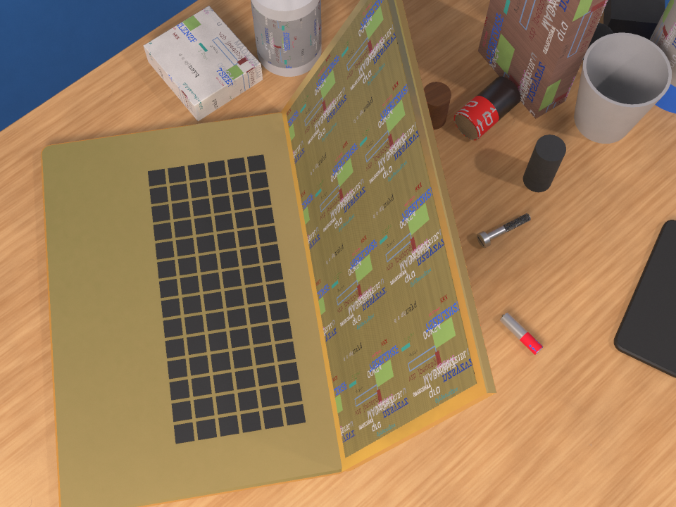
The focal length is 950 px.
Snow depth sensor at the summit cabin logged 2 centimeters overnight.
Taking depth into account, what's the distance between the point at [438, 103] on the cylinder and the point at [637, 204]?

21 centimeters.

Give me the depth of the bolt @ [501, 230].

88 centimeters.

